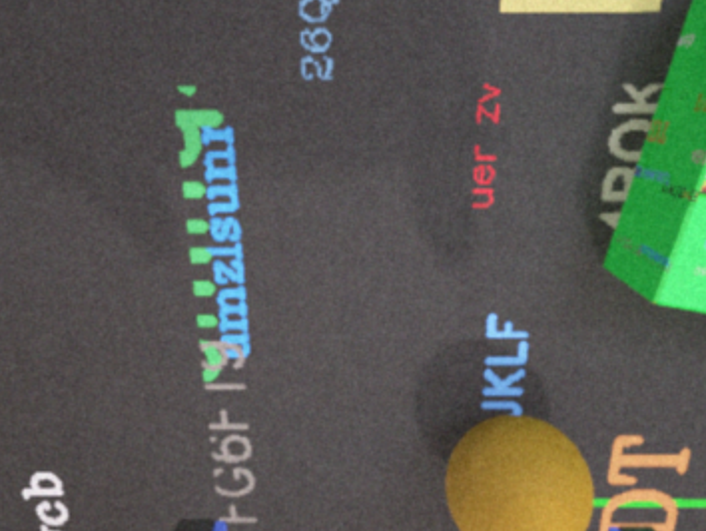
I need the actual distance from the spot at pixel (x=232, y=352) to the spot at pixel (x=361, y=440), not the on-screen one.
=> 4.9 centimeters
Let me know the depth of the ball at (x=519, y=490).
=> 13.7 centimeters
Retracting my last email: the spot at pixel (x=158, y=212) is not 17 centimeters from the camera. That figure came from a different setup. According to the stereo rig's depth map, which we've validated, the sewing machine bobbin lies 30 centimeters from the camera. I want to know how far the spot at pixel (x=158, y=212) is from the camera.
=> 15.7 centimeters
